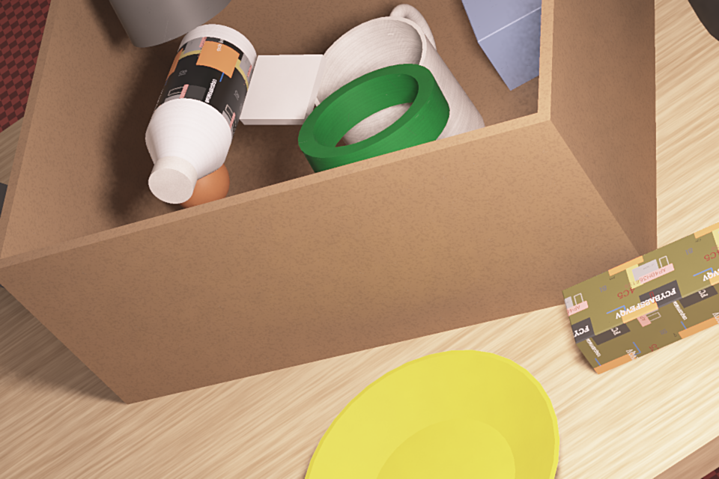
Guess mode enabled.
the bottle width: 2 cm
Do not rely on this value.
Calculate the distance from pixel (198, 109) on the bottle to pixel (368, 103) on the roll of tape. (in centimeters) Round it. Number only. 11
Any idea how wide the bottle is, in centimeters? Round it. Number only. 5
